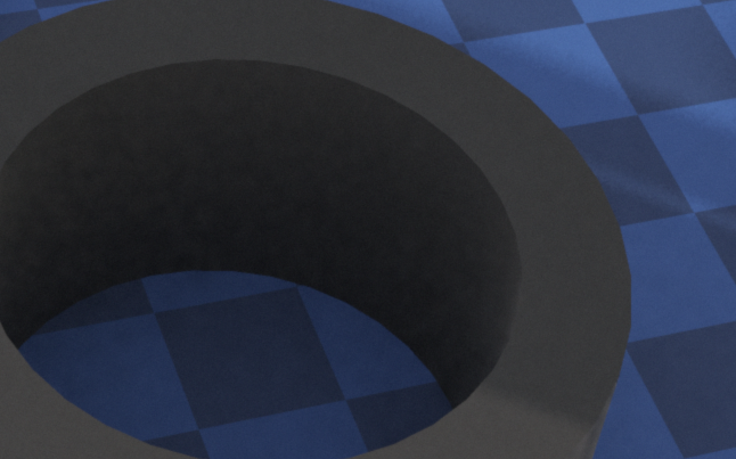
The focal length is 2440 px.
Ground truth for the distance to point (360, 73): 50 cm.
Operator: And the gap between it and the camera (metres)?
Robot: 0.5 m.
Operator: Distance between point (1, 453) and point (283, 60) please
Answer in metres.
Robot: 0.115 m.
